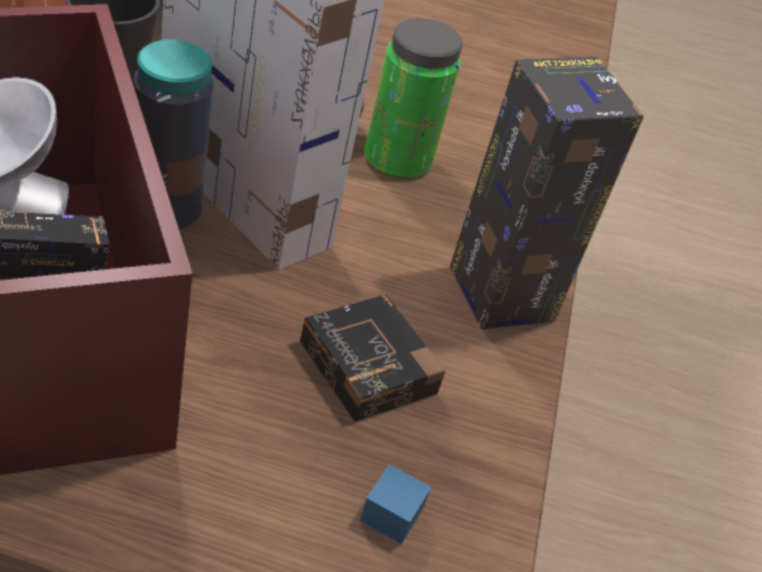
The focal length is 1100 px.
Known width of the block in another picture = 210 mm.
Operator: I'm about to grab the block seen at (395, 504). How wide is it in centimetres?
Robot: 3.4
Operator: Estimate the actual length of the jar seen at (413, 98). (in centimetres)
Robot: 14.1
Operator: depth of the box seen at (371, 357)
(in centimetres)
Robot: 80.6
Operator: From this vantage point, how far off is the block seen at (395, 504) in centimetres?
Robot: 71.7
